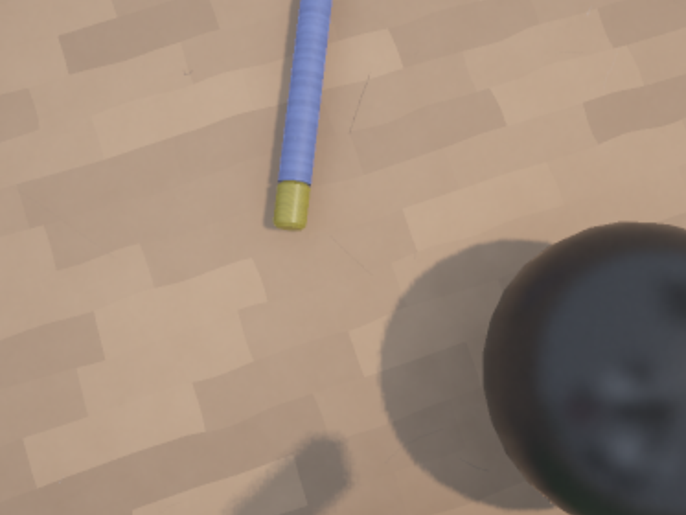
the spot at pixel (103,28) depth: 20 cm
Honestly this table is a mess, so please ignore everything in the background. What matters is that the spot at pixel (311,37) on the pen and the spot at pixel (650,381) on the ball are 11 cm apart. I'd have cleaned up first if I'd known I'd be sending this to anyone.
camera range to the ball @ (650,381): 12 cm
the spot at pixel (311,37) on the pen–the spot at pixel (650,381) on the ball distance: 11 cm
